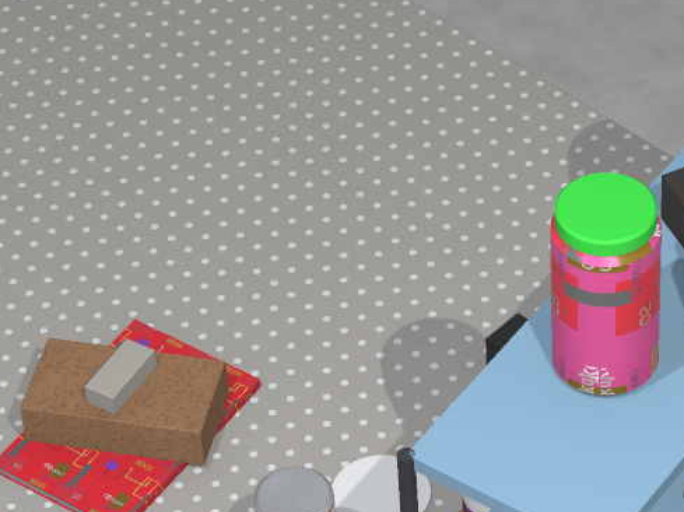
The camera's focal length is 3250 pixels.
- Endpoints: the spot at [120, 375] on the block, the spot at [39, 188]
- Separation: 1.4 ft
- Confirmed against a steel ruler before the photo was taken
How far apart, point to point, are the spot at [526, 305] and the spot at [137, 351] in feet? It comes to 1.5 ft.
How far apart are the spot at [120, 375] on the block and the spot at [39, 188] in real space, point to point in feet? I get 1.4 ft.
